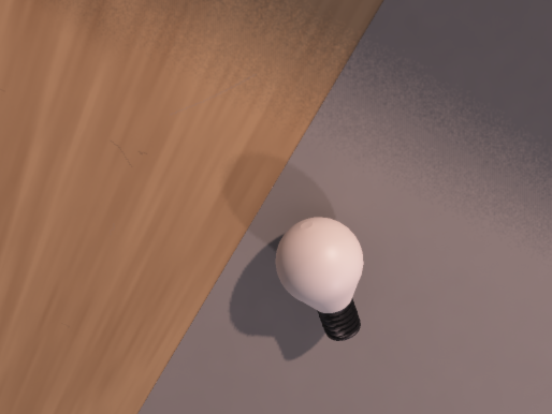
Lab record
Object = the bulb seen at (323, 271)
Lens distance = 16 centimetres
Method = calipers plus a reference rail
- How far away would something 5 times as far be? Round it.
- 80 centimetres
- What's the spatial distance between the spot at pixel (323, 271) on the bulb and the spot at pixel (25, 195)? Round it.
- 11 centimetres
